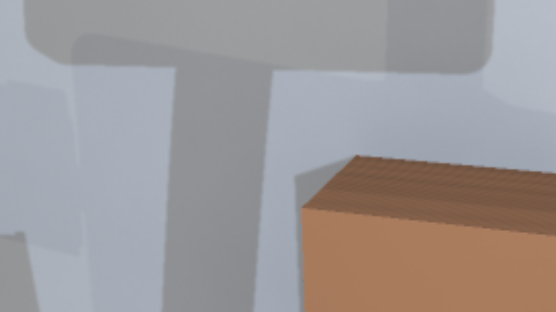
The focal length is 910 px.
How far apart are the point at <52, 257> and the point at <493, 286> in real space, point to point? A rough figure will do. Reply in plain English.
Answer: About 10 centimetres apart.
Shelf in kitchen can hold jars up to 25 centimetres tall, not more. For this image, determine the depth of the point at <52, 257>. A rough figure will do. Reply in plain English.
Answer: Somewhere near 19 centimetres.
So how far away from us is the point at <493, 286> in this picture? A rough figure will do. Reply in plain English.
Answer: The depth is 13 centimetres.
